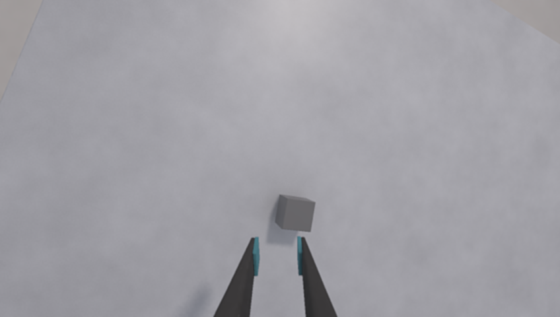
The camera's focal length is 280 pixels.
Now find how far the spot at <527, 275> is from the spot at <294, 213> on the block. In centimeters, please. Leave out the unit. 31.4
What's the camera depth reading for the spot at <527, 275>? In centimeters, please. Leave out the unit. 33.6
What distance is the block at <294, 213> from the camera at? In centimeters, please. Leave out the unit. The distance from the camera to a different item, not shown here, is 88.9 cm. 23.6
